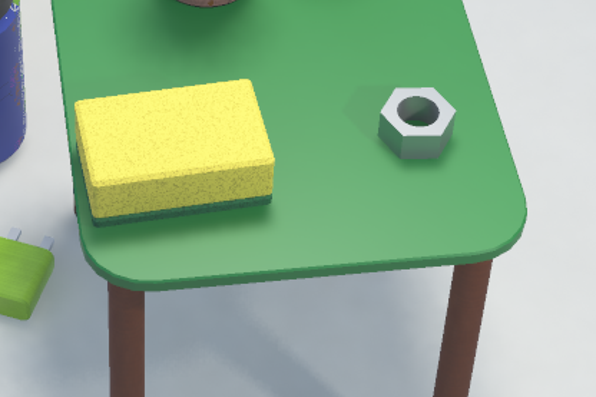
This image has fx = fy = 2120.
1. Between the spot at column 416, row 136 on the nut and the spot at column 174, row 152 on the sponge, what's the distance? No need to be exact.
12 cm
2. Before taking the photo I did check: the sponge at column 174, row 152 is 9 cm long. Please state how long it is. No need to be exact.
9 cm
